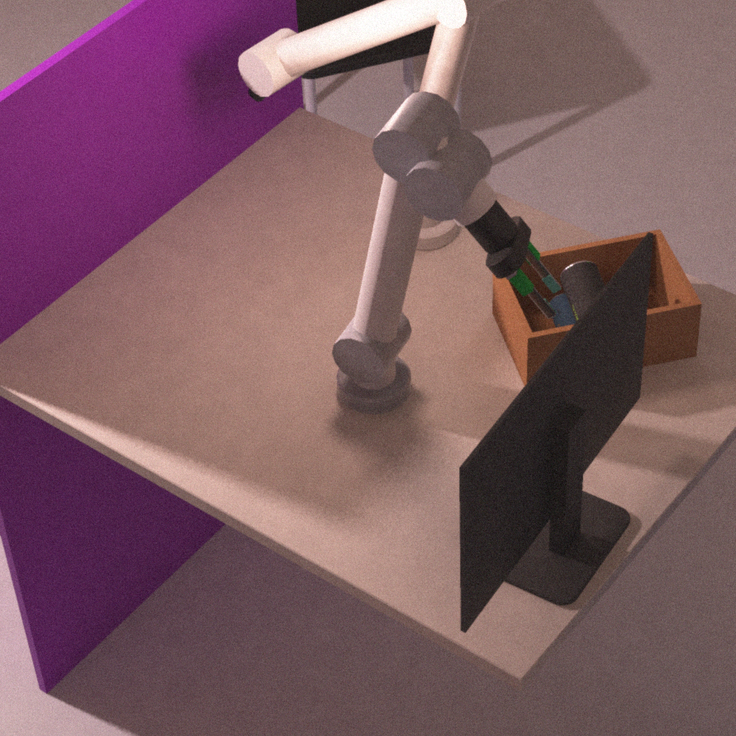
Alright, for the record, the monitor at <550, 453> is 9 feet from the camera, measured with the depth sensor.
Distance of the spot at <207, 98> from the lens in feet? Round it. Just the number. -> 11
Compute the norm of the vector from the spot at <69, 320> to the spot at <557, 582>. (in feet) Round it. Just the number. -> 3
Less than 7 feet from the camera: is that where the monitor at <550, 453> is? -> No.
